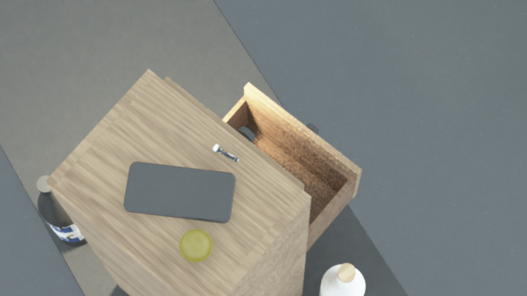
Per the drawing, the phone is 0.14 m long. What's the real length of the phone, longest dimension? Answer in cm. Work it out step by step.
Actual span ≈ 14.0 cm, as given
No estimate is needed, so the answer is 14.0 cm.
